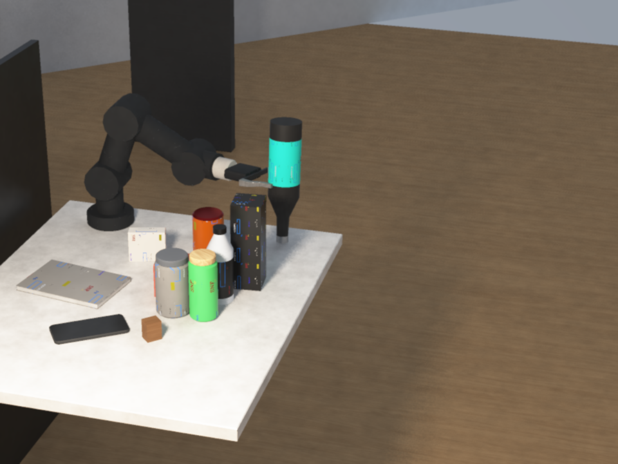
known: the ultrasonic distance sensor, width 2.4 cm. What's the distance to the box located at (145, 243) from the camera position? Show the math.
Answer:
Physical size ≈ 8.6 cm
Edges: (129, 244), (165, 244)
Apparent size = 165 - 129 = 36 px
Focal length ≈ 1270 px
Depth = focal length × physical size / apparent size = 1270 × 8.6 / 36 = 303.4 cm
